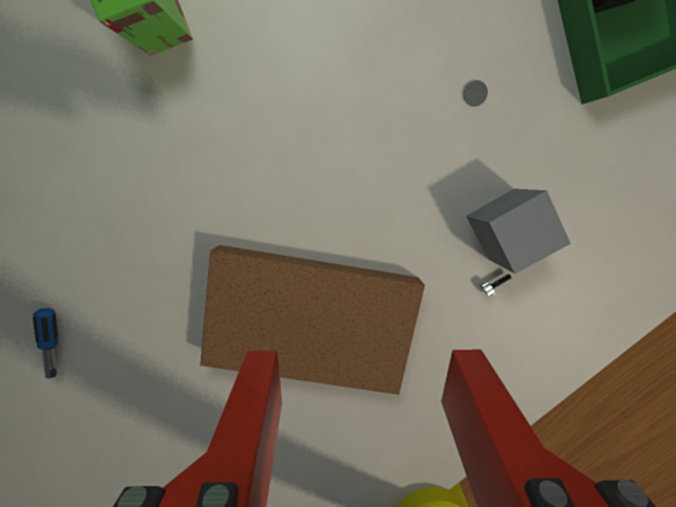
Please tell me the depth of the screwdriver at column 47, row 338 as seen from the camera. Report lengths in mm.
322mm
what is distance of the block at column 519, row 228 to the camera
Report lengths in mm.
268mm
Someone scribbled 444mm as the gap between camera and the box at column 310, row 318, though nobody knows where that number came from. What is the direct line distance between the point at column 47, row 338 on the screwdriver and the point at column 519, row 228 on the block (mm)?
439mm
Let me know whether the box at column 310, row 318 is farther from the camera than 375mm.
no
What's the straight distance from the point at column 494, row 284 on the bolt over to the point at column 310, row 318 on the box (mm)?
178mm
